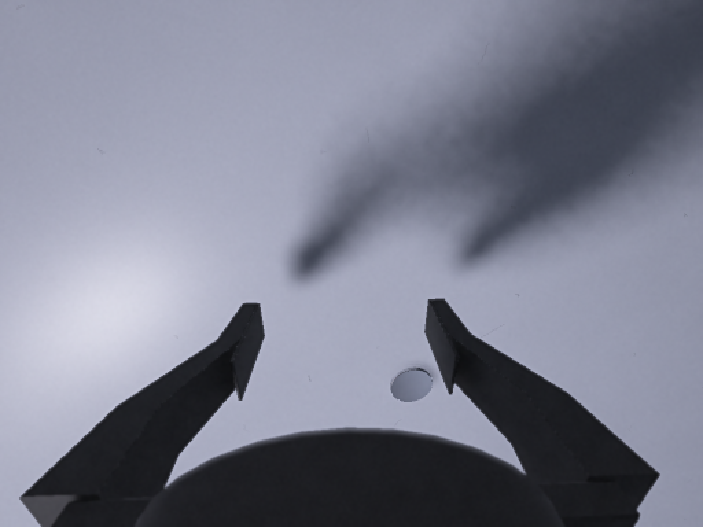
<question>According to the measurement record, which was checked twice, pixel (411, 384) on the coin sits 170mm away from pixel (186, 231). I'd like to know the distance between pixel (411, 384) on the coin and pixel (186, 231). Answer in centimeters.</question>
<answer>17 cm.</answer>
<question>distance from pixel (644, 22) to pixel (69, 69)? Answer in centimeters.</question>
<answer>25 cm.</answer>
